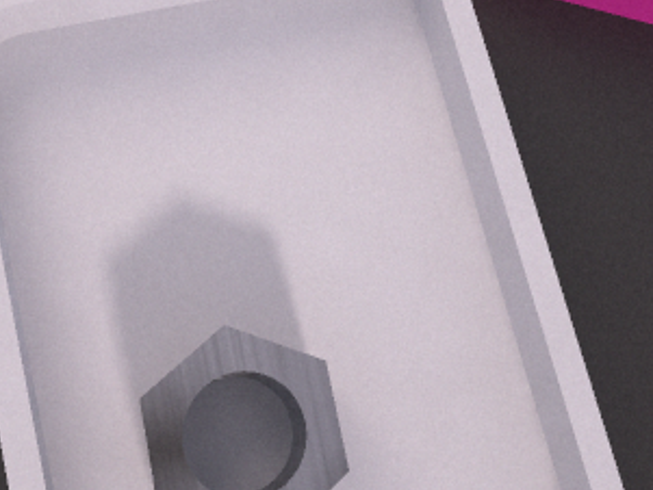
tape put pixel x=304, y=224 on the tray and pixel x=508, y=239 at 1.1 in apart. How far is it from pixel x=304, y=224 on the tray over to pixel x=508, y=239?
1.1 in
